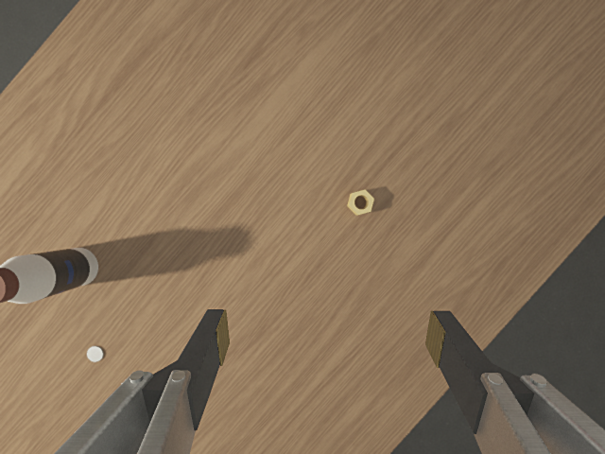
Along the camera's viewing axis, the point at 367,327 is 0.37 metres out.
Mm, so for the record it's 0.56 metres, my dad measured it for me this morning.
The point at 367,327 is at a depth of 0.56 metres.
